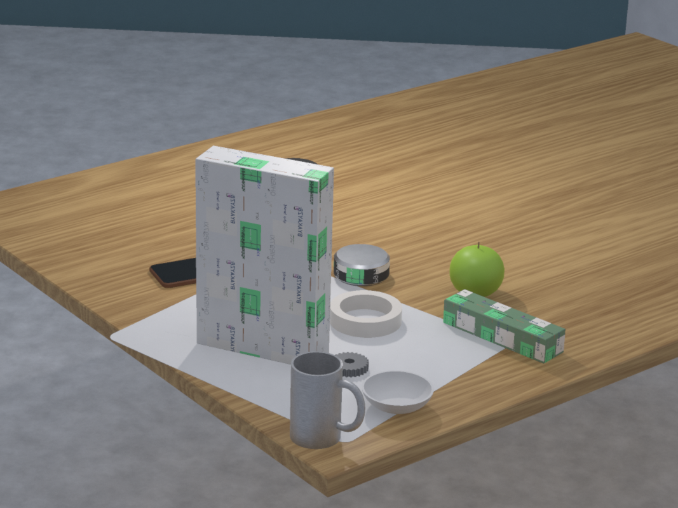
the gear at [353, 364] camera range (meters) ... 2.5
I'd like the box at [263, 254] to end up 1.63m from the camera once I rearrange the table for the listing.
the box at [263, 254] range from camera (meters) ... 2.46
